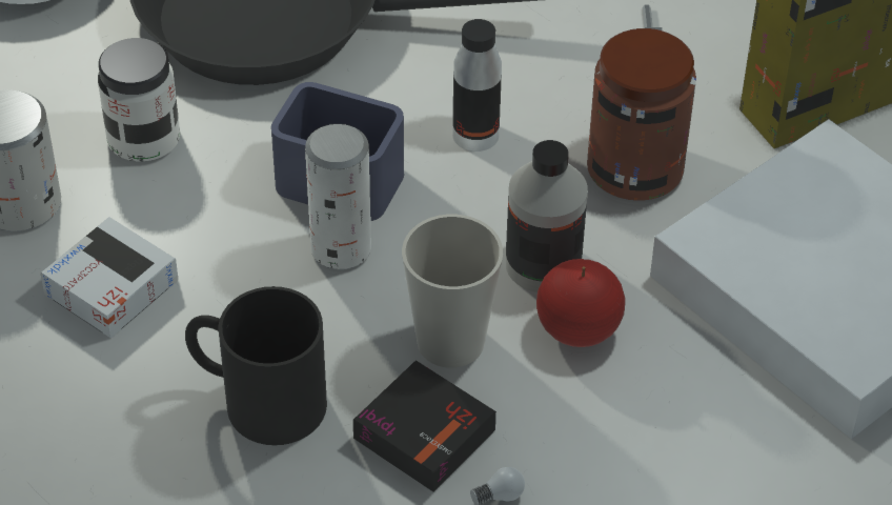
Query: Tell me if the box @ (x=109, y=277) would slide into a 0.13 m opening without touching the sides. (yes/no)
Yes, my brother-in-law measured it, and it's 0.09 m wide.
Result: Yes.
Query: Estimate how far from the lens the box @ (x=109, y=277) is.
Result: The distance from the camera to the box @ (x=109, y=277) is 1.81 m.
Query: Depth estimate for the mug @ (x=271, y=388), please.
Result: Along the camera's viewing axis, the mug @ (x=271, y=388) is 1.68 m out.
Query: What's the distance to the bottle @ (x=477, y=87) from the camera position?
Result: Along the camera's viewing axis, the bottle @ (x=477, y=87) is 1.9 m out.
